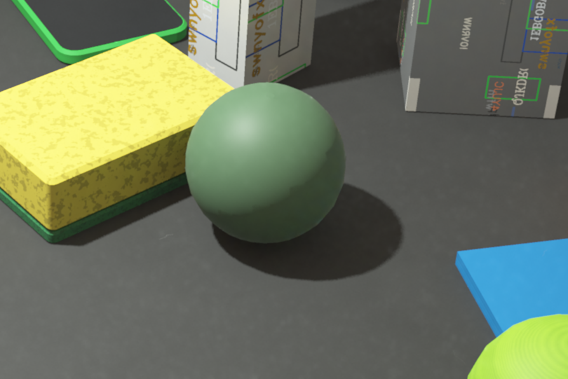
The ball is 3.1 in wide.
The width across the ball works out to 3.1 in.
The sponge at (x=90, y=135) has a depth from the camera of 30.9 in.
